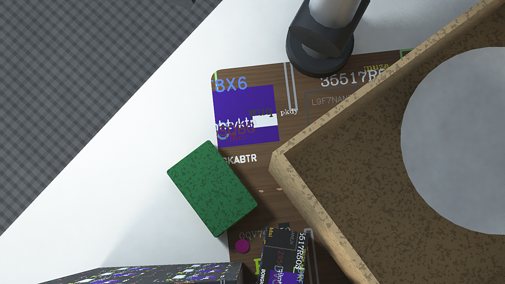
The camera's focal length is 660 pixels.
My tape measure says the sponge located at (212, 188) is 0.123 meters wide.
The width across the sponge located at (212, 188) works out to 0.123 meters.
